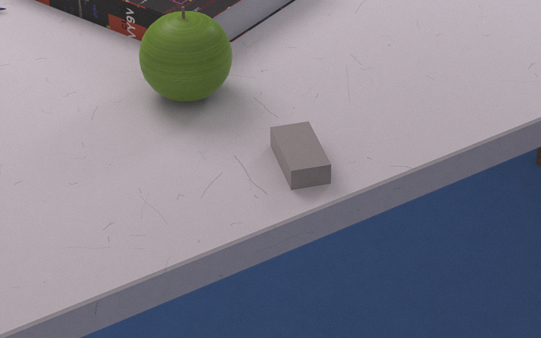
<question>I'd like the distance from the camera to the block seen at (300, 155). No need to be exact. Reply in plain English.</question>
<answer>It's 101 cm away.</answer>
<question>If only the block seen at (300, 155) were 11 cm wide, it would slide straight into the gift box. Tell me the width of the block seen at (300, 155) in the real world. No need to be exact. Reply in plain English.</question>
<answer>It's about 3 cm across.</answer>
